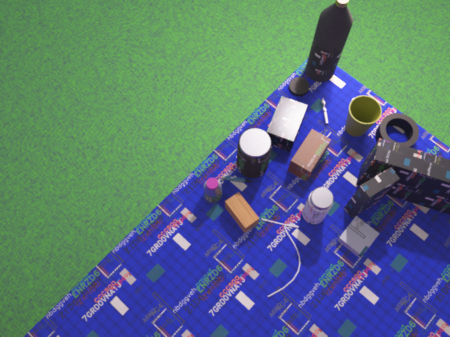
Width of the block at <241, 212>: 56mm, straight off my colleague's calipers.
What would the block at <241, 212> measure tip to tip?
104mm.

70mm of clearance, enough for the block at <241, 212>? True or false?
True.

